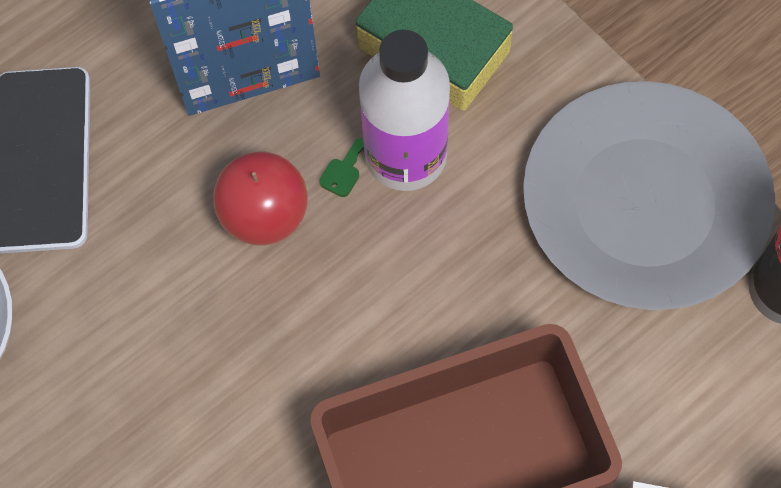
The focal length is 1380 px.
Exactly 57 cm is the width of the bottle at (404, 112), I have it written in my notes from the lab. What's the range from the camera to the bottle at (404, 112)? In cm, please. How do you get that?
57 cm can't be right, so I'll go by the picture.
True span ~ 5.7 cm
Edge pixels: (360, 110), (448, 110)
Span in pixels = 448 - 360 = 88 px
Depth = focal length * true span / span in pixels = 1380 * 5.7 / 88 = 89.4 cm
